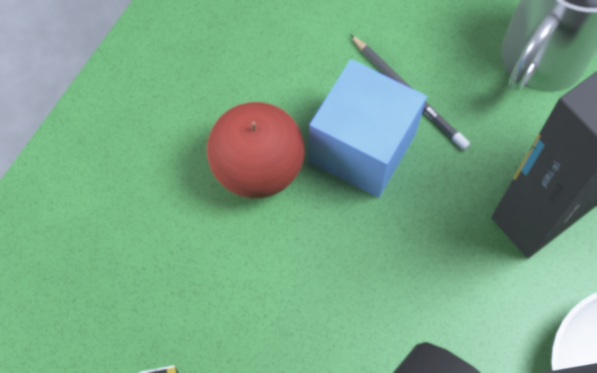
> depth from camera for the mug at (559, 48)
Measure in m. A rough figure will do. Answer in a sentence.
Relative to the camera, the mug at (559, 48) sits at a depth of 0.65 metres.
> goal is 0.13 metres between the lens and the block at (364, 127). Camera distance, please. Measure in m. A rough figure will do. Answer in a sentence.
Along the camera's viewing axis, the block at (364, 127) is 0.63 metres out.
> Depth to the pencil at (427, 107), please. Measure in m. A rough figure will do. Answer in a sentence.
The depth of the pencil at (427, 107) is 0.69 metres.
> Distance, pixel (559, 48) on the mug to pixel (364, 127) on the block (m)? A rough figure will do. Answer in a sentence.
The straight-line distance between pixel (559, 48) on the mug and pixel (364, 127) on the block is 0.16 metres.
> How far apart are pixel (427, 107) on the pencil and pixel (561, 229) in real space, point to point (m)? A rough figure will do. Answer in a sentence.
Taking depth into account, pixel (427, 107) on the pencil and pixel (561, 229) are 0.14 metres apart.
